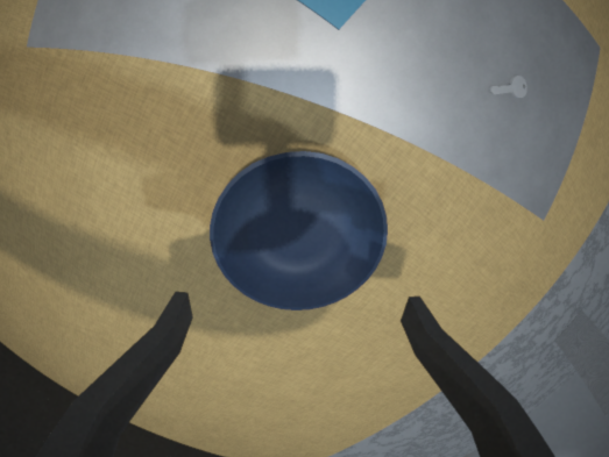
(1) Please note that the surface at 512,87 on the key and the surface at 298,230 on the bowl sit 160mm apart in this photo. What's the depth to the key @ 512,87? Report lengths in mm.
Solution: 129
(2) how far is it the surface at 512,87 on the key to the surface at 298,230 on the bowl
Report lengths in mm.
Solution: 160
